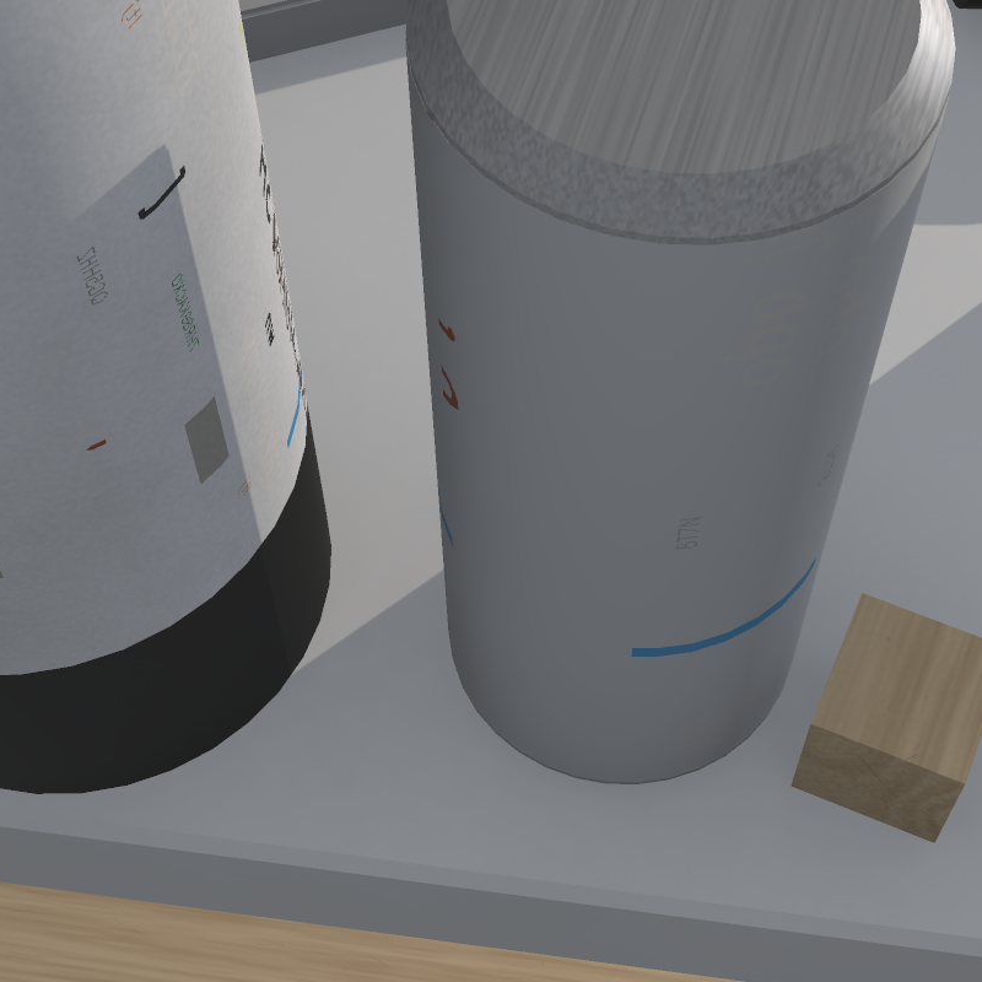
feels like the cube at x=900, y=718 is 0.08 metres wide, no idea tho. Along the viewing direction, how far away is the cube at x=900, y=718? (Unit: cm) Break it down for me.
Actual span: about 2.2 cm
Endpoints: (824, 688), (976, 747)
Span in the image = sqrt((976 - 824)^2 + (747 - 688)^2) = 163 px
Focal length: about 1880 px
Depth = focal length * actual span / span in the image = 1880 * 2.2 / 163 = 25.4 cm
